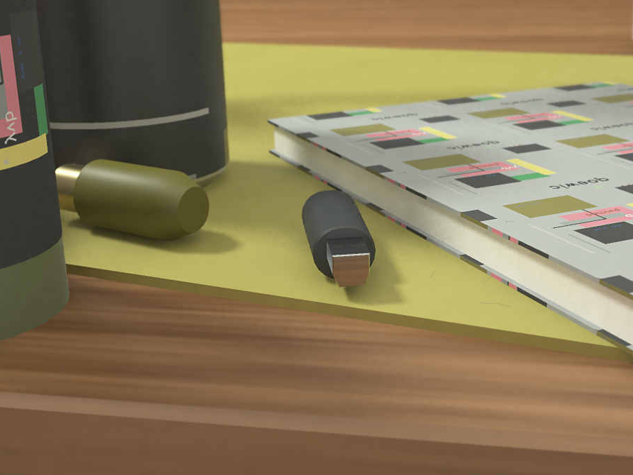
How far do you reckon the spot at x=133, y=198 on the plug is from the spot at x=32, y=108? Approximately 51 mm.
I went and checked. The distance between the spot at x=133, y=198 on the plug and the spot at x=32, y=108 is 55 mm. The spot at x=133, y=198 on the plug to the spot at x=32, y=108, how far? 55 mm.
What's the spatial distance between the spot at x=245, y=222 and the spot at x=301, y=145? Approximately 66 mm.
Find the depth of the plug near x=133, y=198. Approximately 277 mm.
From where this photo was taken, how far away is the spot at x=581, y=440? Approximately 177 mm.
